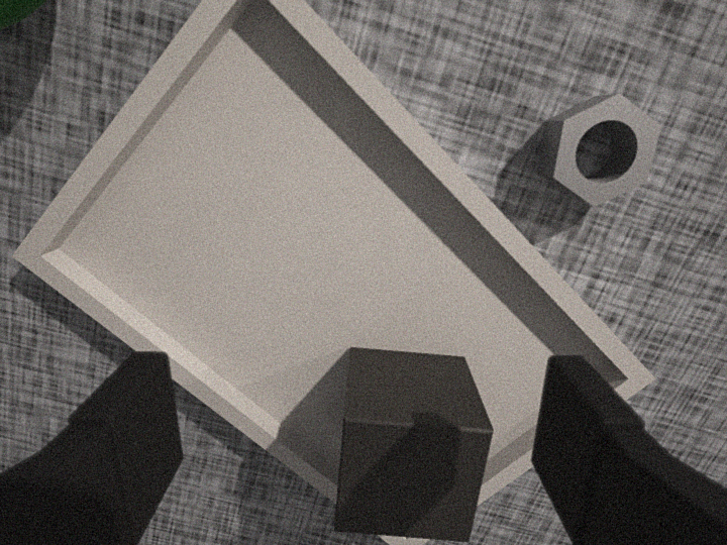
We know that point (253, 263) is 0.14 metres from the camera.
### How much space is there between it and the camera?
That's 0.14 metres.

